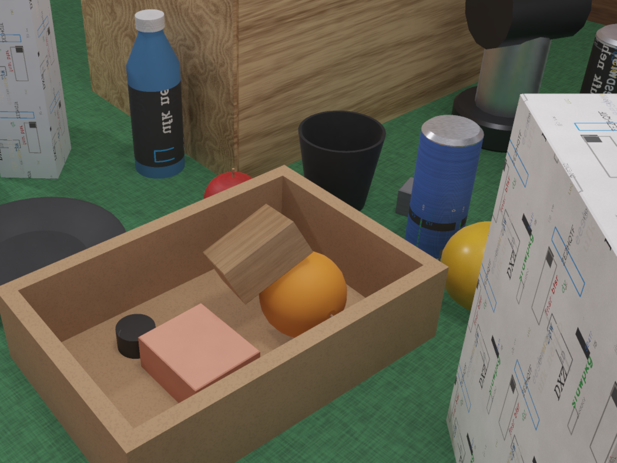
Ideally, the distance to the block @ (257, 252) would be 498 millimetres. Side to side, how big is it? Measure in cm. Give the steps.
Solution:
Distance from the camera ≈ 61.1 cm
Opposite edges: (222, 279), (294, 224)
Size in pixels = √((294 − 222)² + (279 − 224)²) = 91 px
Focal length ≈ 790 px
True size = distance from the camera × size in pixels ÷ focal length = 61.1 × 91 ÷ 790 = 7.0 cm
